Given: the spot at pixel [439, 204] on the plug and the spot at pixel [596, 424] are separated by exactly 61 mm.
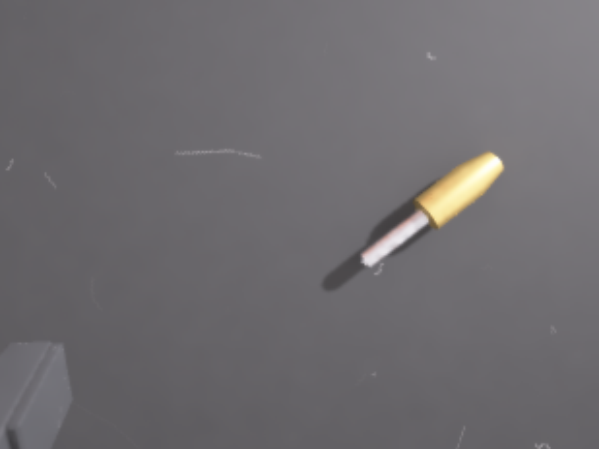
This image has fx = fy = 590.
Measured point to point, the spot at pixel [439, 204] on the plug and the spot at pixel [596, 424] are 61 mm apart.
